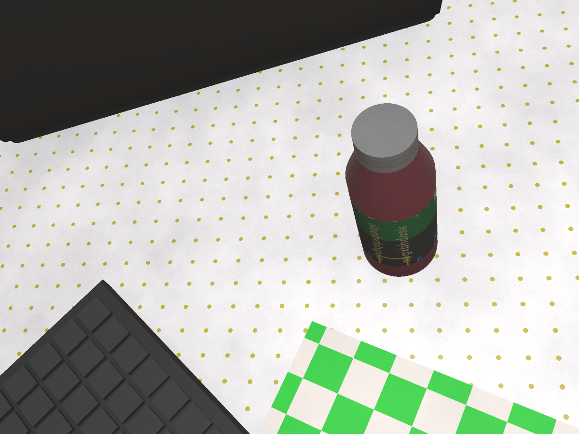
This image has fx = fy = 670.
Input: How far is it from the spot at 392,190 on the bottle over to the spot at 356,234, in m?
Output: 0.099m
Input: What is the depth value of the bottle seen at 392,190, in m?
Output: 0.313m
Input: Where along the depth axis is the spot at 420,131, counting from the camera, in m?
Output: 0.435m
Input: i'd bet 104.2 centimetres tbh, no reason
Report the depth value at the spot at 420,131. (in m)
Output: 0.435m
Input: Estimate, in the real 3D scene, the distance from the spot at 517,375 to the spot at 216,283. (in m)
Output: 0.182m
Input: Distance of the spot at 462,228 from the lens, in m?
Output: 0.397m
